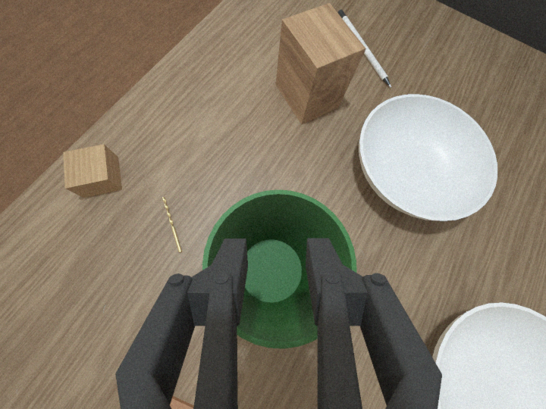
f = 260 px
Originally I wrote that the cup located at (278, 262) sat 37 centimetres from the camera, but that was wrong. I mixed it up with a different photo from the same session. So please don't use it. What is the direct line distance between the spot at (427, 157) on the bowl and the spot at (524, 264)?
14.6 centimetres
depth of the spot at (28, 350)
21.4 centimetres
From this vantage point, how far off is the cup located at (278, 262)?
24.5 centimetres
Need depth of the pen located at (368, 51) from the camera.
32.7 centimetres
